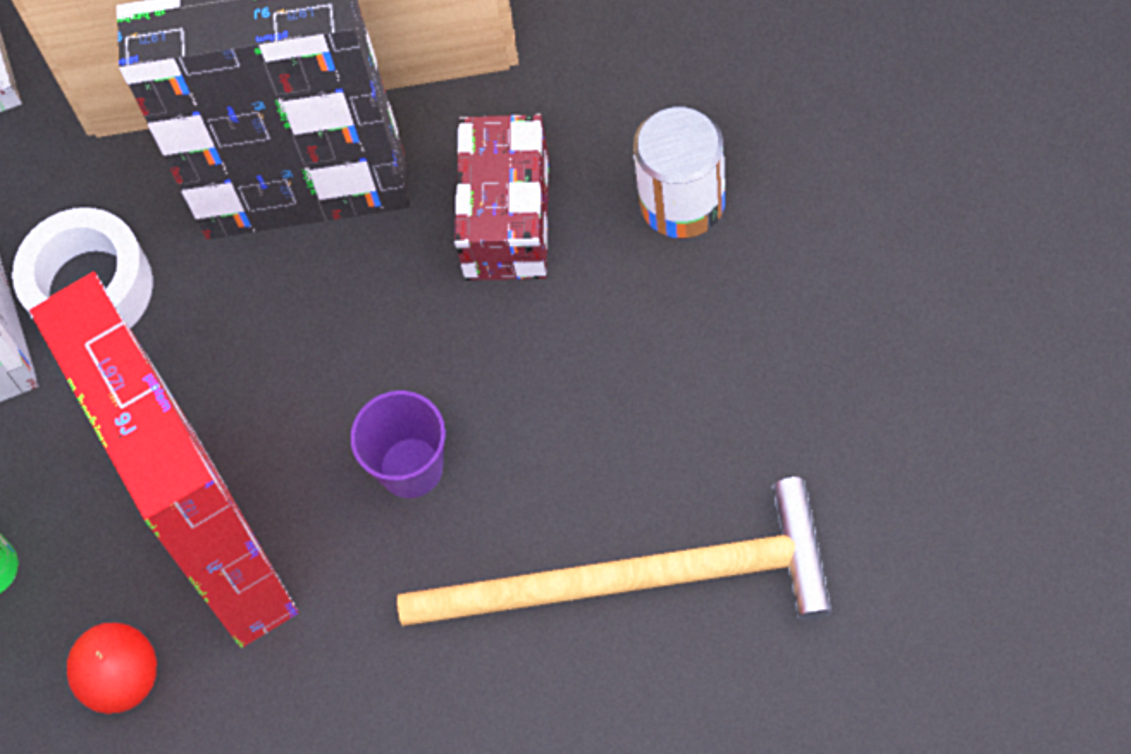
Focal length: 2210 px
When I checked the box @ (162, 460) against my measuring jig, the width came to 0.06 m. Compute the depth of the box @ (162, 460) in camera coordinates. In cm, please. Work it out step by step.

Physical size = 6.0 cm, as given
Edges: (126, 483), (199, 441)
Size in pixels = √((199 - 126)² + (483 - 441)²) = 84 px
Distance from the camera = focal length · physical size / size in pixels = 2210 · 6.0 / 84 = 157.9 cm
